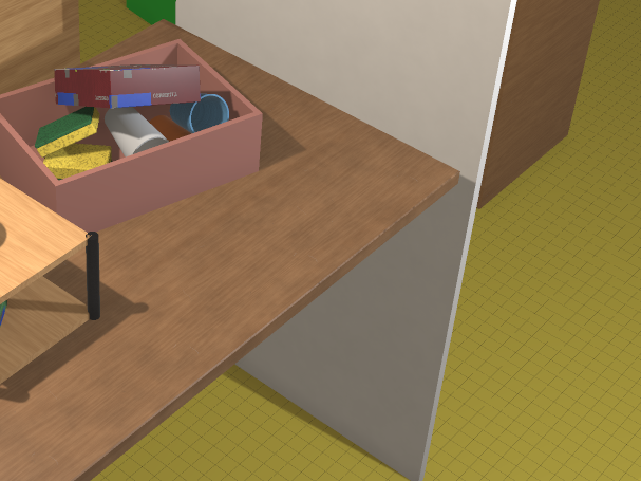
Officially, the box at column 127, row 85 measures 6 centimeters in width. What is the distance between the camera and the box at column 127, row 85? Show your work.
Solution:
True size: about 6.0 cm (as stated)
Edges: (126, 65), (128, 106)
Size in the image = sqrt((128 - 126)^2 + (106 - 65)^2) = 41 px
Focal length: about 1380 px
Distance from the camera = focal length * true size / size in the image = 1380 * 6.0 / 41 = 202.0 cm
